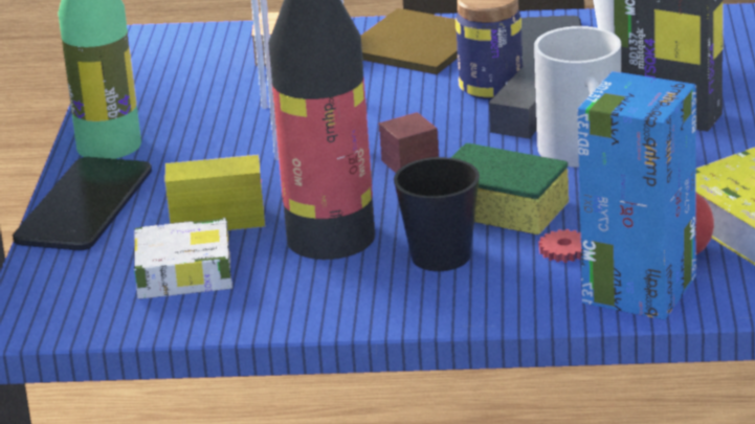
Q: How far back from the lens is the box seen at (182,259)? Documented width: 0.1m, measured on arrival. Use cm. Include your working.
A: True span = 10.0 cm (given)
Opposite edges: (134, 263), (228, 253)
Apparent span = √((228 − 134)² + (263 − 253)²) = 95 px
Focal length ≈ 2150 px
Depth = focal length × true span ÷ apparent span = 2150 × 10.0 ÷ 95 = 226.3 cm
